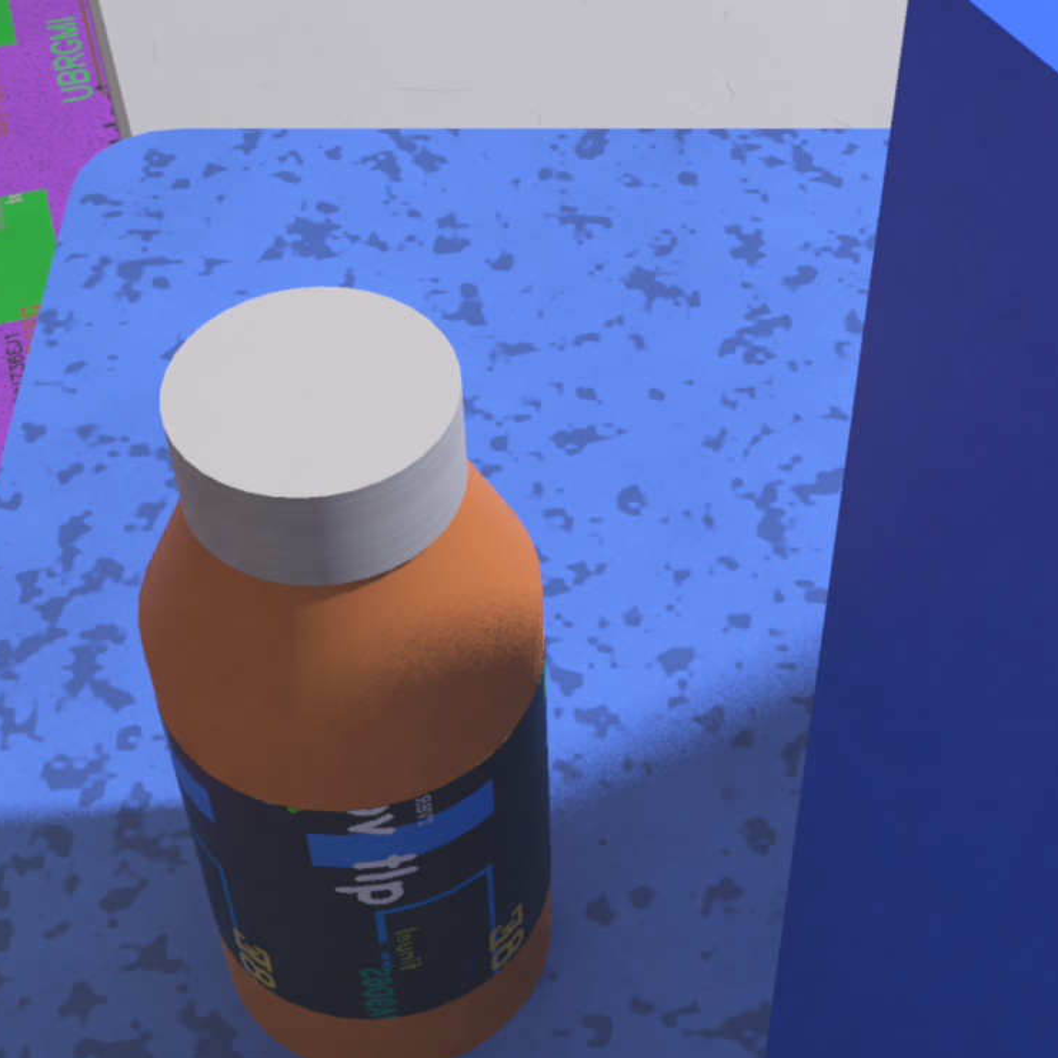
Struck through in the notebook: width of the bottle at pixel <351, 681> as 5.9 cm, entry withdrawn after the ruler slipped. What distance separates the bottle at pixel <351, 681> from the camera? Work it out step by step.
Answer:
Real span: about 4.3 cm
Opposite edges: (162, 727), (543, 630)
Span in pixels = sqrt((543 - 162)^2 + (727 - 630)^2) = 393 px
Focal length: about 2050 px
Depth = focal length * real span / span in pixels = 2050 * 4.3 / 393 = 22.4 cm
